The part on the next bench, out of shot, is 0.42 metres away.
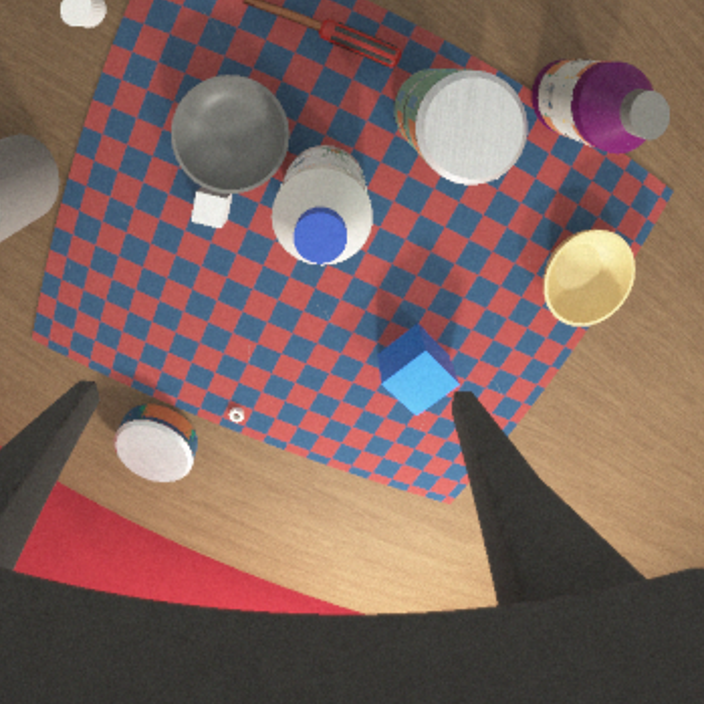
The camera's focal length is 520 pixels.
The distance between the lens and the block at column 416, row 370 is 0.433 metres.
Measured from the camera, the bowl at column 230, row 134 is 0.369 metres away.
